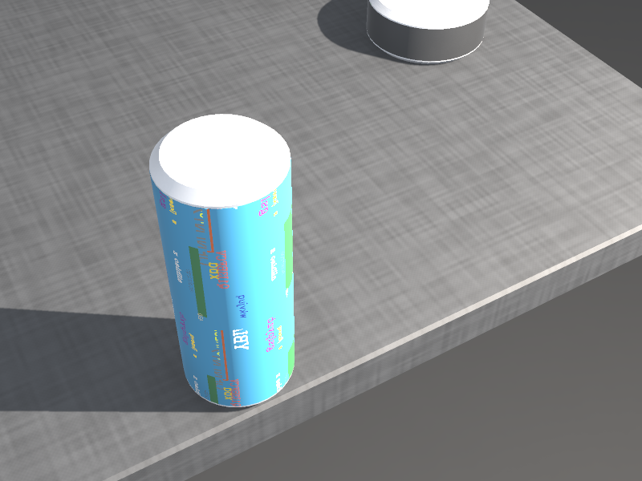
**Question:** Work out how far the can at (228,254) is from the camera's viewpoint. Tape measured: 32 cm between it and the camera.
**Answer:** 32 cm

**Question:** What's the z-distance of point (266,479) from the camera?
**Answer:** 137.5 cm

